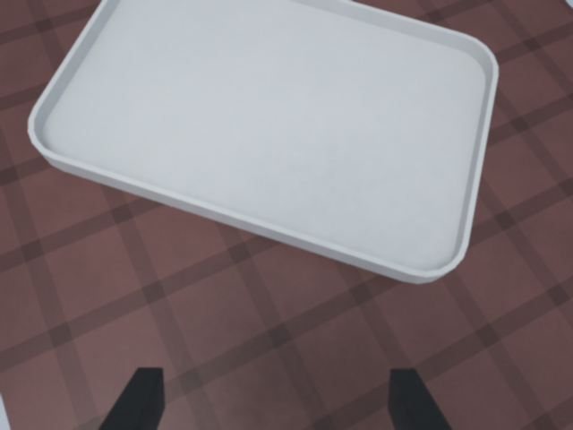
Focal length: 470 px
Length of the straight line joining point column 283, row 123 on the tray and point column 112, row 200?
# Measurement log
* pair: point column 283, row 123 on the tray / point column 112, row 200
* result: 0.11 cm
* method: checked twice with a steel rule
That 0.11 cm doesn't fit this picture. I'd estimate 10 cm.
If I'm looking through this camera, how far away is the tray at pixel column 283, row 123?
About 26.3 cm
